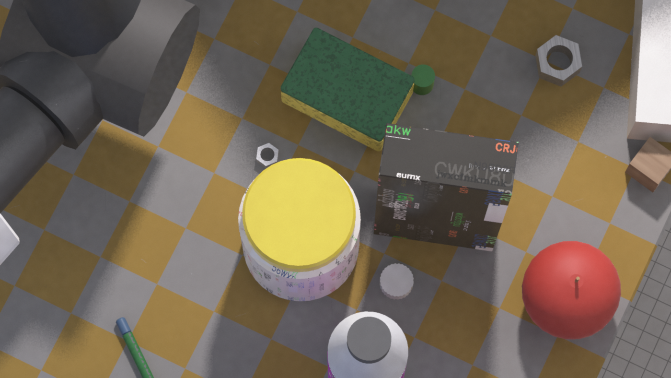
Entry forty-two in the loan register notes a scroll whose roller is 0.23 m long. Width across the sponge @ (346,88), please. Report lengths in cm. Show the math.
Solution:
Distance ≈ 160.4 cm
Edge pixels: (328, 125), (365, 52)
Size in the image = sqrt((365 - 328)^2 + (125 - 52)^2) = 82 px
Focal length ≈ 2100 px
Actual size = distance * size in the image / focal length = 160.4 * 82 / 2100 = 6.3 cm
